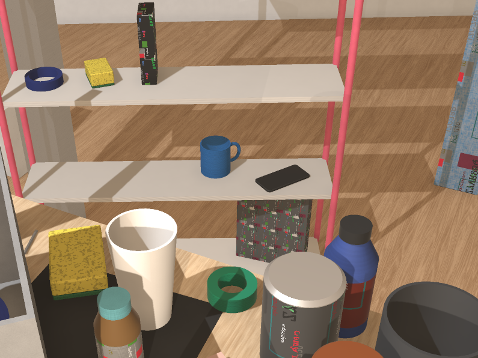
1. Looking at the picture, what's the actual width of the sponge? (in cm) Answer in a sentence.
The width across the sponge works out to 6.2 centimeters.
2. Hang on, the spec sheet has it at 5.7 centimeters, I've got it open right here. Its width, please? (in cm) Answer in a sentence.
Measured across, the sponge comes to 5.7 centimeters.
